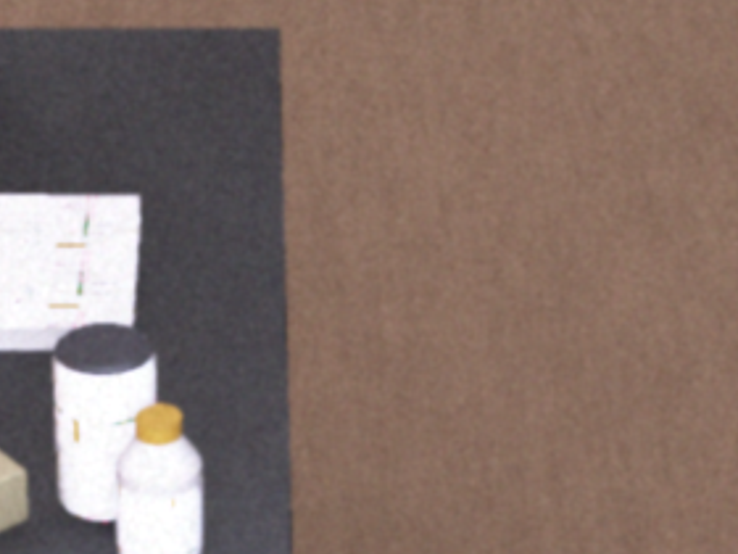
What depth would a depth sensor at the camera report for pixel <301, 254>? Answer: 3.39 m
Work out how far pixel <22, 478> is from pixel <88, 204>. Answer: 0.41 m
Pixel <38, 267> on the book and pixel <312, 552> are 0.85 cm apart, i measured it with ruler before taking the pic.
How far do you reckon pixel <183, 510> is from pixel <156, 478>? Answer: 0.03 m
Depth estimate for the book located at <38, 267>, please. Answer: 2.05 m
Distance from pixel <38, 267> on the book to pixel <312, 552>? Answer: That 0.85 cm doesn't fit this picture. I'd estimate 0.85 m.
